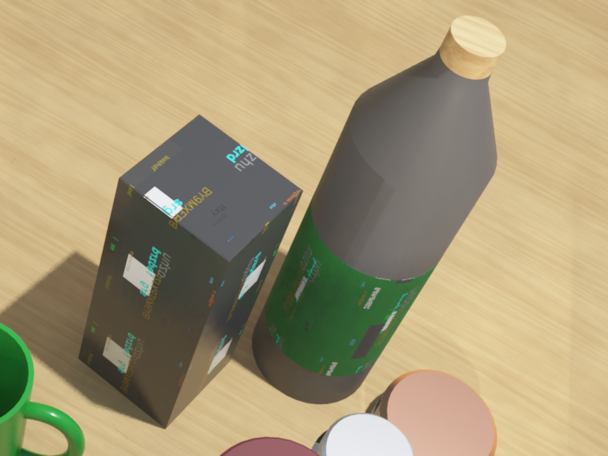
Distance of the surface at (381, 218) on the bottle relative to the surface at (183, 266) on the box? around 113 mm
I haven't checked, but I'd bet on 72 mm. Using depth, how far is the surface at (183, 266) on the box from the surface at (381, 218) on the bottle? around 113 mm
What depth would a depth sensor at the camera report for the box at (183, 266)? around 608 mm
